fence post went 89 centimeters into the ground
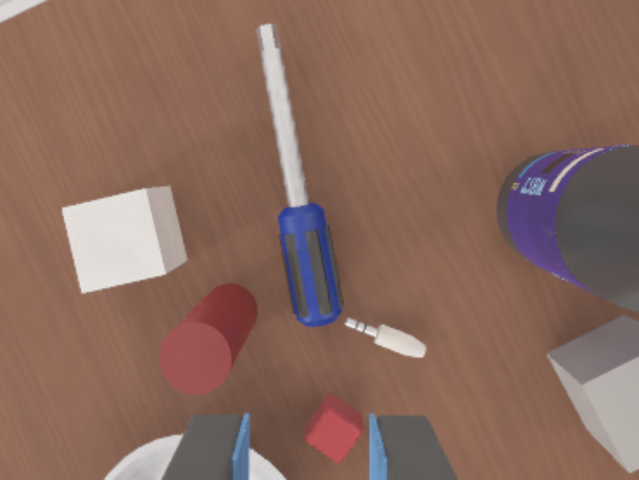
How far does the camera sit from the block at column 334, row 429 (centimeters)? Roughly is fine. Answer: 24
